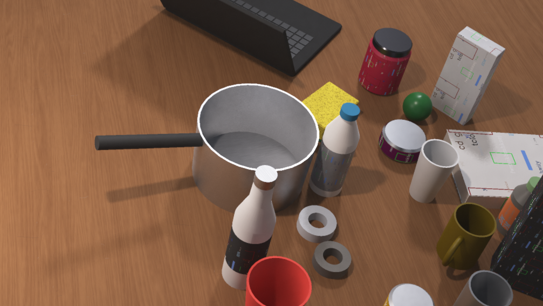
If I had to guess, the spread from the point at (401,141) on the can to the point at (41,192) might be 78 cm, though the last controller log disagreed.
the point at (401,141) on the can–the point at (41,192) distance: 63.4 cm.
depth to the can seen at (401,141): 144.1 cm.
